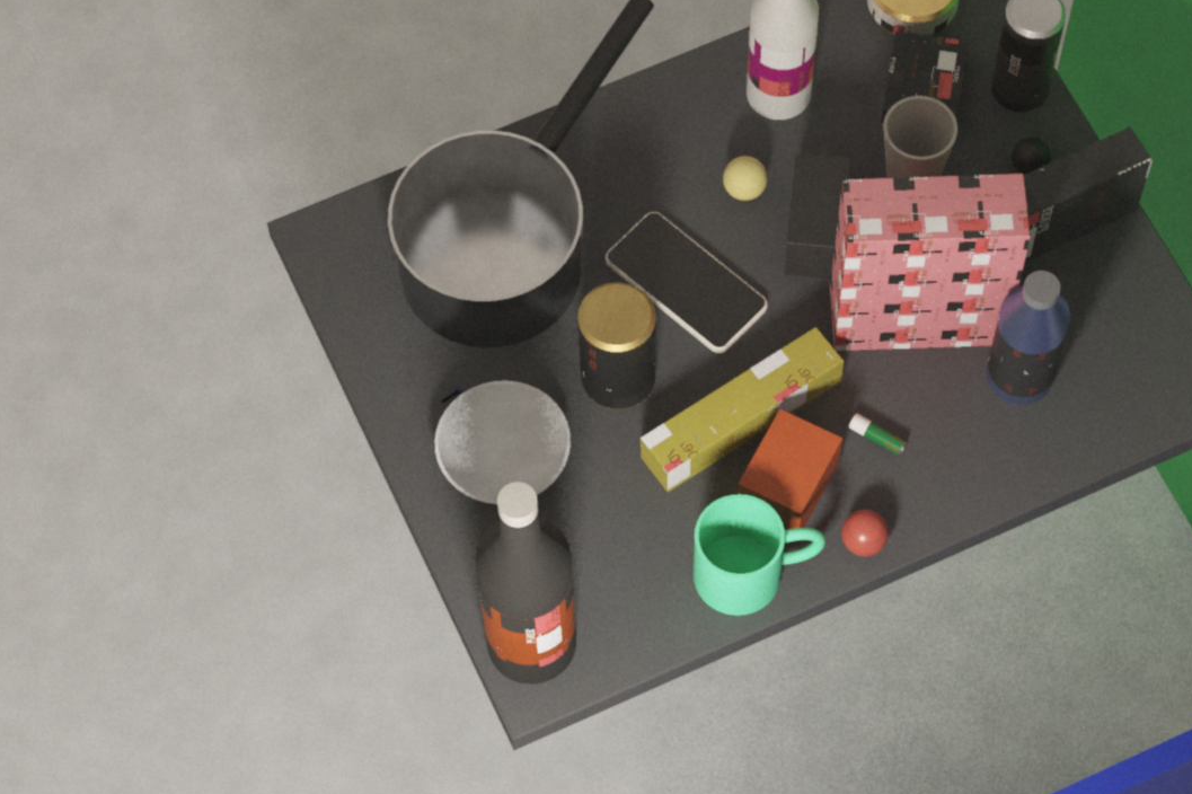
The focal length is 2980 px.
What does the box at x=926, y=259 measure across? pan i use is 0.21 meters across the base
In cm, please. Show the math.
Distance from the camera: about 250.4 cm
Opposite edges: (833, 265), (1024, 259)
Size in the image = sqrt((1024 - 833)^2 + (265 - 259)^2) = 191 px
Real size = distance from the camera * size in the image / focal length = 250.4 * 191 / 2980 = 16.0 cm
